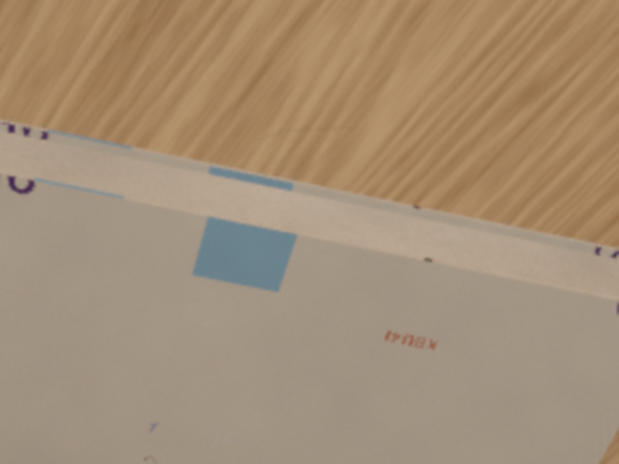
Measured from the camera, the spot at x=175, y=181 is 0.235 m away.
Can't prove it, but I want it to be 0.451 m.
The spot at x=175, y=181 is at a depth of 0.235 m.
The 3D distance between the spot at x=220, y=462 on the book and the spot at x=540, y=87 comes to 0.103 m.
